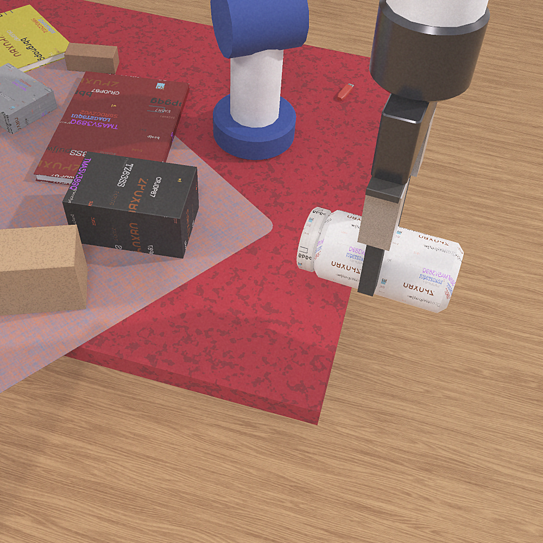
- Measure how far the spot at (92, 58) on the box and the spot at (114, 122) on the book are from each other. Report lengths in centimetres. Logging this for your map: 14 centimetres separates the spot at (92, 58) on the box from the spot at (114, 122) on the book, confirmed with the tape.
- 14 cm
